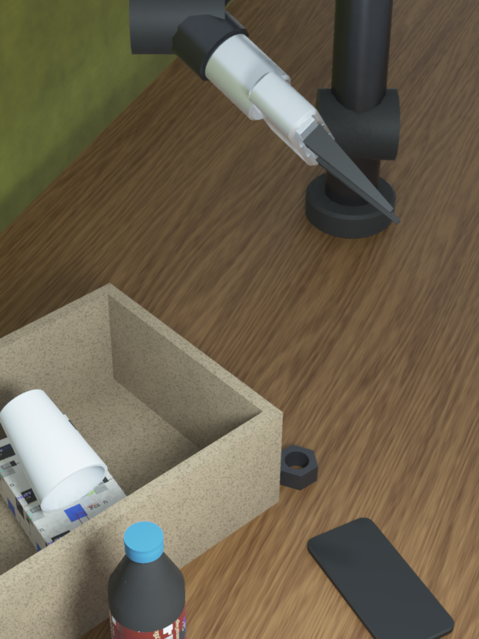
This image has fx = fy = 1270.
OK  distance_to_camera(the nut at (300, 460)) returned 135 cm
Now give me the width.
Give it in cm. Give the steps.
Distance ≈ 135.0 cm (as stated)
Edge pixels: (281, 466), (317, 468)
Apparent size = √((317 - 281)² + (468 - 466)²) = 36 px
Real size = distance × apparent size / focal length = 135.0 × 36 / 1270 = 3.8 cm
